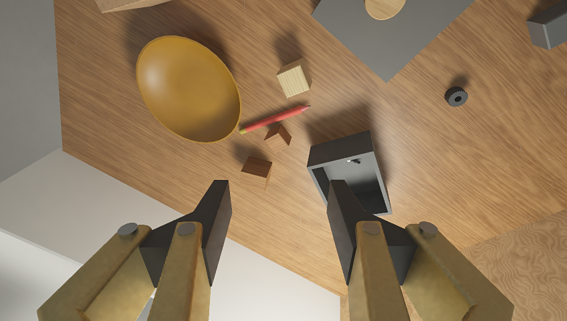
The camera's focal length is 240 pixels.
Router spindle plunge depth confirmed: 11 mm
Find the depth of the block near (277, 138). Roughly 425 mm.
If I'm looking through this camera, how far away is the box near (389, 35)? Estimated at 303 mm.
